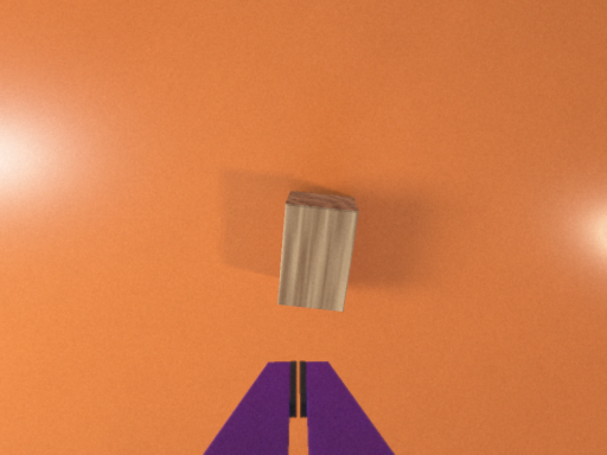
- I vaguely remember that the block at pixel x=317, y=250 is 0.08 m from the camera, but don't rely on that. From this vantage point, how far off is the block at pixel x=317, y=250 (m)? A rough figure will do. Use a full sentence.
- The range from the camera to the block at pixel x=317, y=250 is 0.2 m.
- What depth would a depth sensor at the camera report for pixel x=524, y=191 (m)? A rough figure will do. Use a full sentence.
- The range from the camera to pixel x=524, y=191 is 0.22 m.
